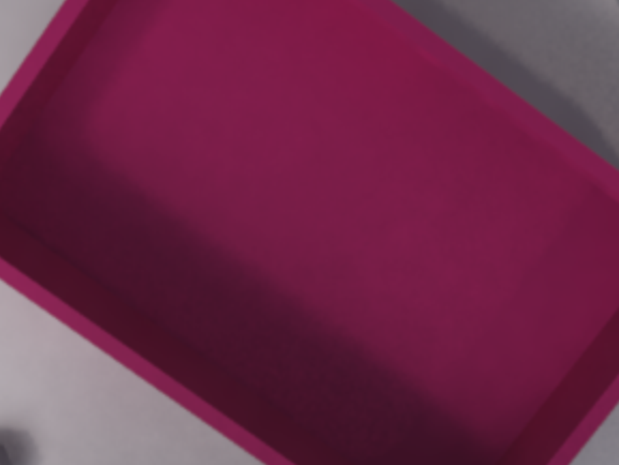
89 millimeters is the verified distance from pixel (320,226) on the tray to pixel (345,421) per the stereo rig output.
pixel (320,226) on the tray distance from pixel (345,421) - 89 millimeters
